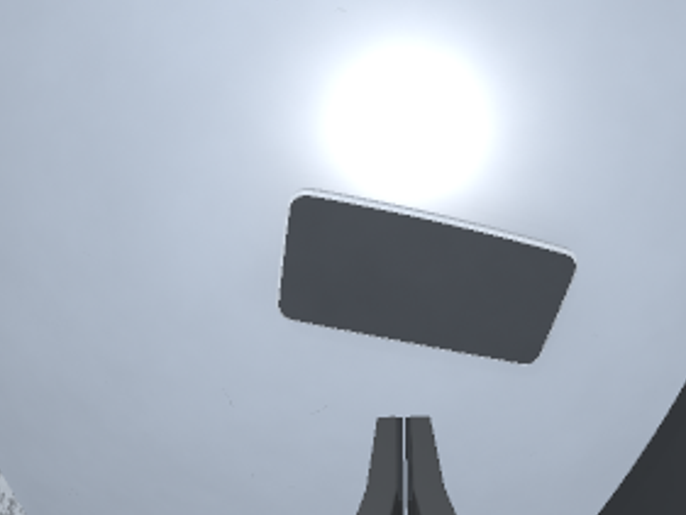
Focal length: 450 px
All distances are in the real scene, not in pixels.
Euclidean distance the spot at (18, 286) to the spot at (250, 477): 21.8 cm
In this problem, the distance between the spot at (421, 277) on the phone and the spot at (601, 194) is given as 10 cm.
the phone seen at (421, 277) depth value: 21.2 cm
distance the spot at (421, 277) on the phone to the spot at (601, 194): 10 cm
